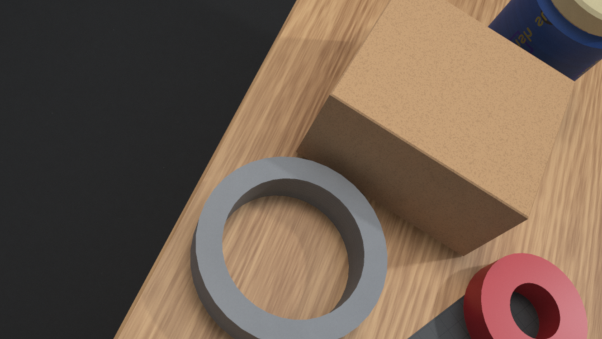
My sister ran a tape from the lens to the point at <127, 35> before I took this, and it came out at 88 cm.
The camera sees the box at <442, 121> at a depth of 23 cm.
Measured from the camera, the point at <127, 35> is 88 cm away.
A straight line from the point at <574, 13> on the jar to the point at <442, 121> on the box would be 8 cm long.
